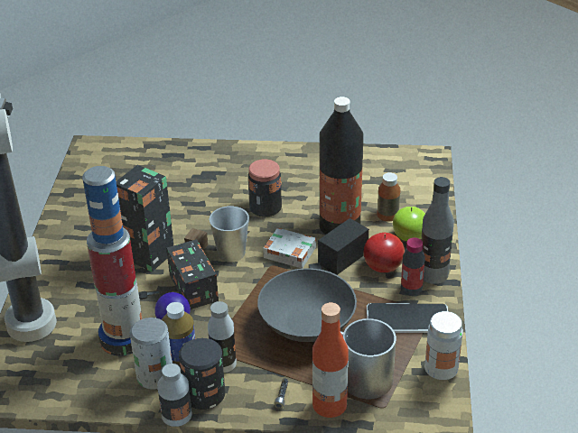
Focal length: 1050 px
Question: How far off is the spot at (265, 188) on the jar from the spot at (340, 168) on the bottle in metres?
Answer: 0.19 m.

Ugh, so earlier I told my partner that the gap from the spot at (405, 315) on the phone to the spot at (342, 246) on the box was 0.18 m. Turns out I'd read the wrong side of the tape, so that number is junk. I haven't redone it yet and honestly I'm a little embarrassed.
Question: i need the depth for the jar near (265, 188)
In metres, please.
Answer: 2.19 m.

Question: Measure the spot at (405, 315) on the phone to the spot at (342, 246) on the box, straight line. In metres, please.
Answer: 0.19 m.

